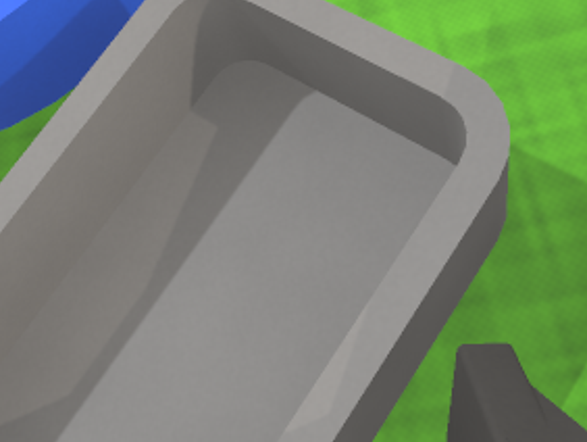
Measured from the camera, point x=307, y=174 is 0.13 meters away.
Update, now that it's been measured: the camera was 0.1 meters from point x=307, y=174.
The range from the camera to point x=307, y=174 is 0.1 meters.
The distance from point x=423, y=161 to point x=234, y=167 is 0.02 meters.
